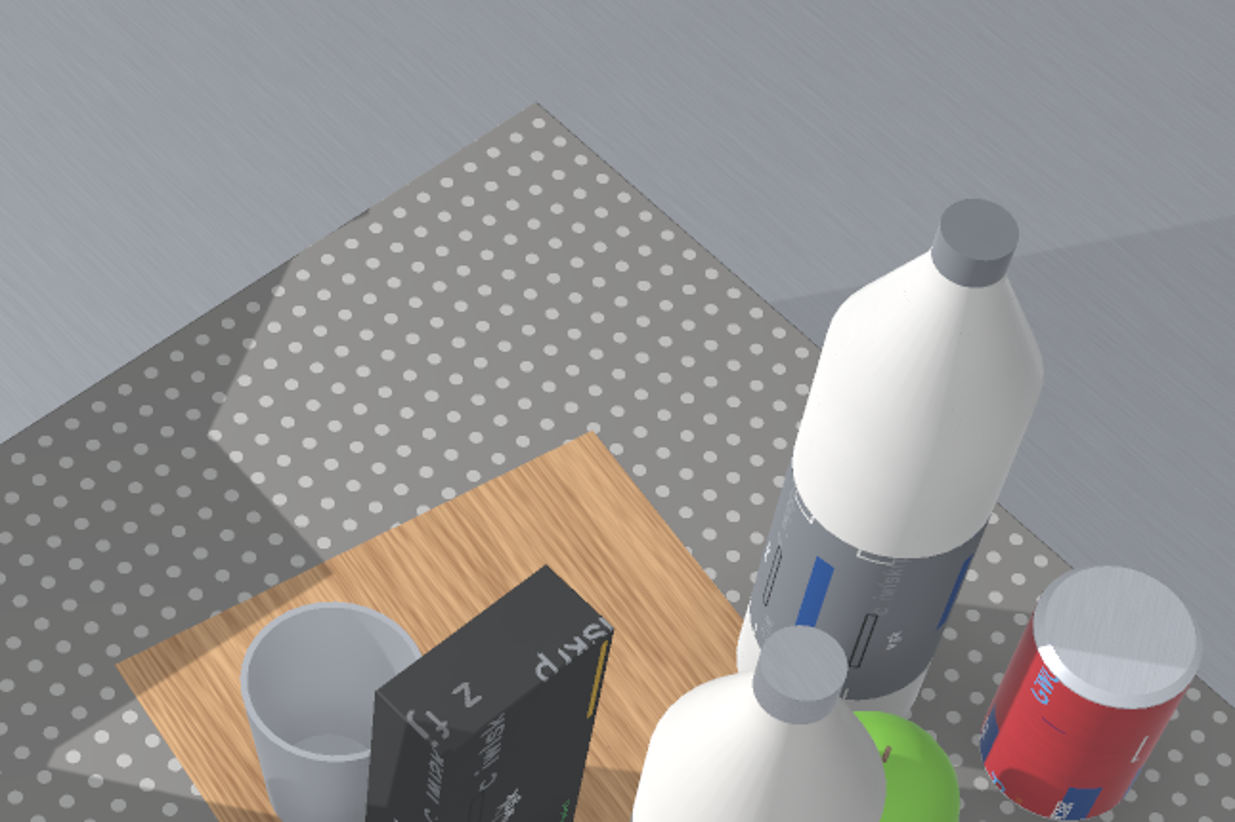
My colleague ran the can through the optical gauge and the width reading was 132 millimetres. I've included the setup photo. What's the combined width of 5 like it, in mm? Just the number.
660
